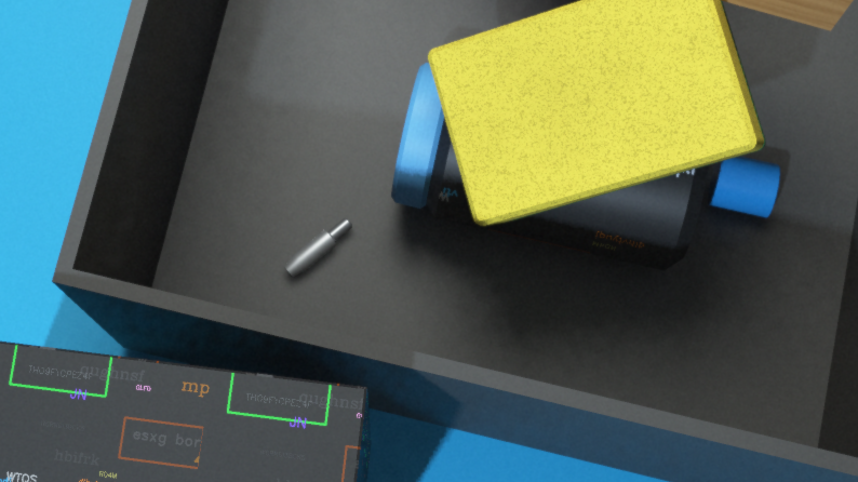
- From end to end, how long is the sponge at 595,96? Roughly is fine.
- About 0.11 meters.
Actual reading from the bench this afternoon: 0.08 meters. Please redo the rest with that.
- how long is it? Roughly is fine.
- 0.08 meters.
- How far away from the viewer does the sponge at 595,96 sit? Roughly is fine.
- About 0.46 meters.
